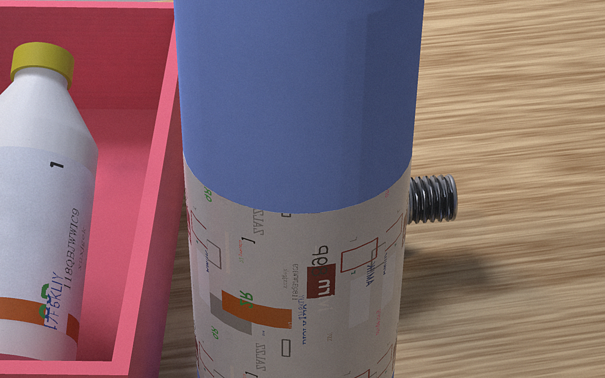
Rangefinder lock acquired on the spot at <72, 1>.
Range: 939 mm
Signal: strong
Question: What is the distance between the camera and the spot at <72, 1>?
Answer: 939 mm

